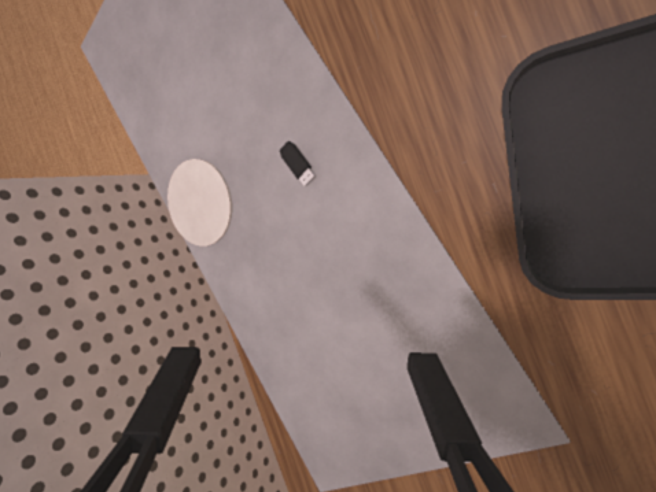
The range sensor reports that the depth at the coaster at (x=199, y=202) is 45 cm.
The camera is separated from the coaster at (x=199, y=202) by 45 cm.
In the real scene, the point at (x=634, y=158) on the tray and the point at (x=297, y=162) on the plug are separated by 26.1 cm, point to point.
